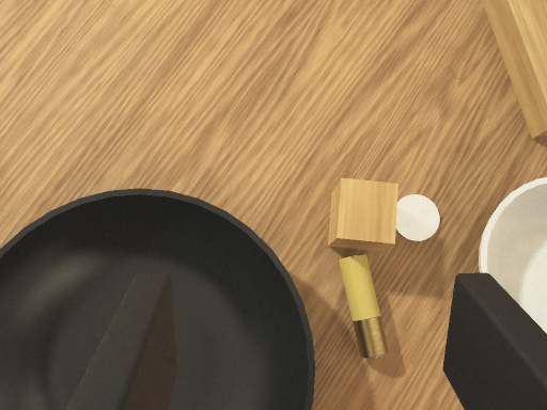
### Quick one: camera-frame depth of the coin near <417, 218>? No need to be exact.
The distance between the lens and the coin near <417, 218> is 27 cm.

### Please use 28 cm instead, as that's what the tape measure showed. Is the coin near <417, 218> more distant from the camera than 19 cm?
yes

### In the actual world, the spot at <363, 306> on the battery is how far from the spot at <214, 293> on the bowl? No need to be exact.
The straight-line distance between the spot at <363, 306> on the battery and the spot at <214, 293> on the bowl is 8 cm.

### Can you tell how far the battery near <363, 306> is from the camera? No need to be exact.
Along the camera's viewing axis, the battery near <363, 306> is 26 cm out.

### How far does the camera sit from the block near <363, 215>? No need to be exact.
The camera is separated from the block near <363, 215> by 25 cm.

